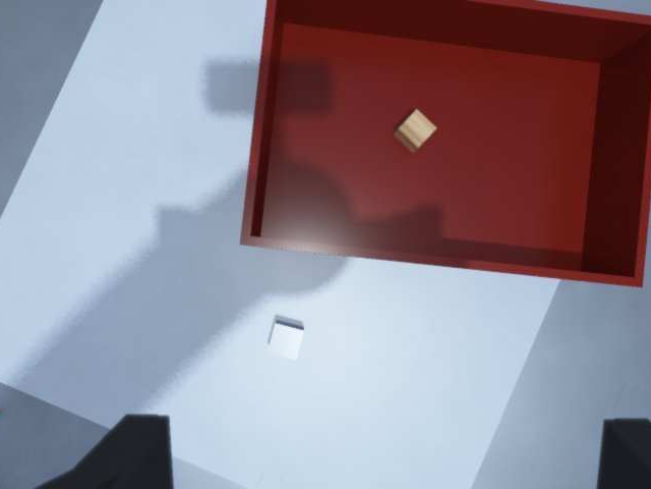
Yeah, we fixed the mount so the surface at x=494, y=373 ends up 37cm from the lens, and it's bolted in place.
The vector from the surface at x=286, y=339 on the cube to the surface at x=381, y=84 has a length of 18.6cm.
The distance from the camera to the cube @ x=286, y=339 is 34.7cm.
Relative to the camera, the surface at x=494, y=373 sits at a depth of 37cm.
